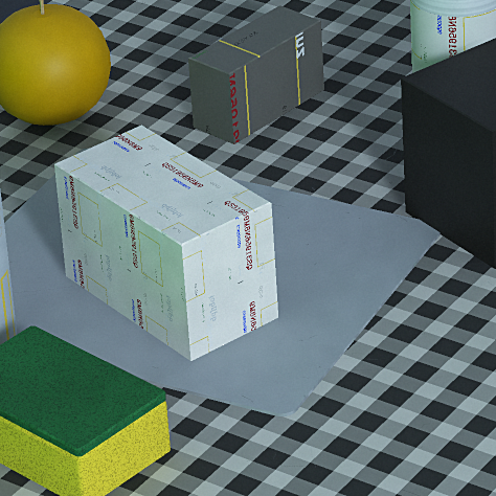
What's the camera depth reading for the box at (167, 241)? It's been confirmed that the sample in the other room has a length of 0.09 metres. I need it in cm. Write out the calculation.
Real span ≈ 15.6 cm
Opposite edges: (56, 163), (277, 313)
Span in pixels = √((277 − 56)² + (313 − 163)²) = 267 px
Focal length ≈ 3020 px
Distance from the camera = focal length × real span / span in pixels = 3020 × 15.6 / 267 = 176.4 cm
